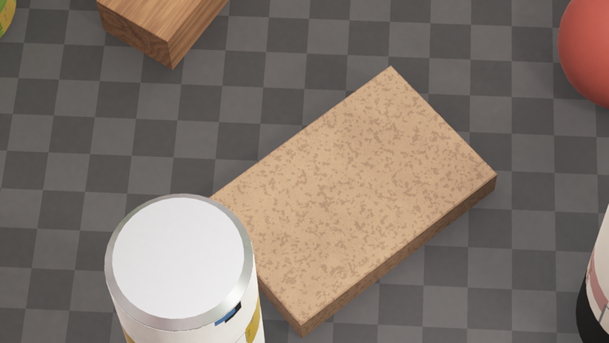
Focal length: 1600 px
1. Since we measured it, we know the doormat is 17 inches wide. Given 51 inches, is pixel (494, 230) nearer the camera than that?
yep
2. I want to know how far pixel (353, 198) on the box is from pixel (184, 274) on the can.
approx. 6 inches
